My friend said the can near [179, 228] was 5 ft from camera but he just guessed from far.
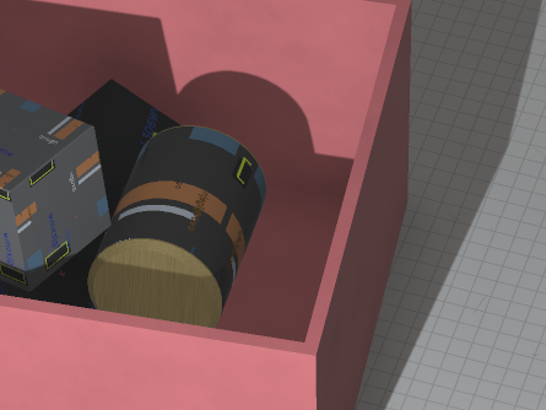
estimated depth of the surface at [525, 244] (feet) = 7
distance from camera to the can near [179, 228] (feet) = 7
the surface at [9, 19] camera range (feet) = 7
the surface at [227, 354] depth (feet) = 7
